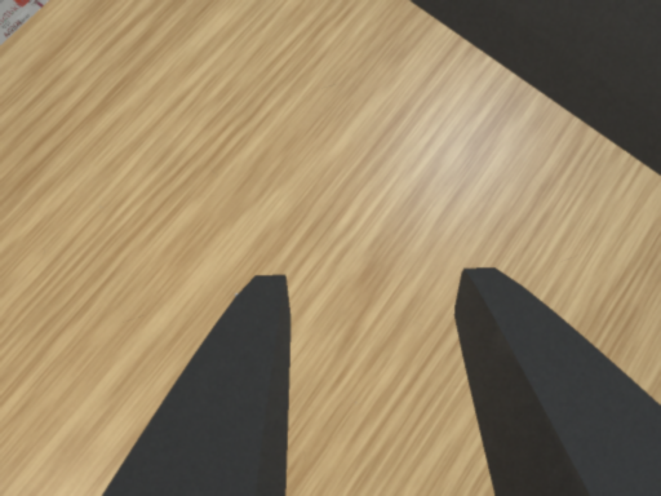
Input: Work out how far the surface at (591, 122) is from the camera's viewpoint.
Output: 65.7 centimetres
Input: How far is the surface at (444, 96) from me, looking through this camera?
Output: 44.3 centimetres
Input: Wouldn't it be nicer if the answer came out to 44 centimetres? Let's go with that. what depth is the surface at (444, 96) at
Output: 44.3 centimetres
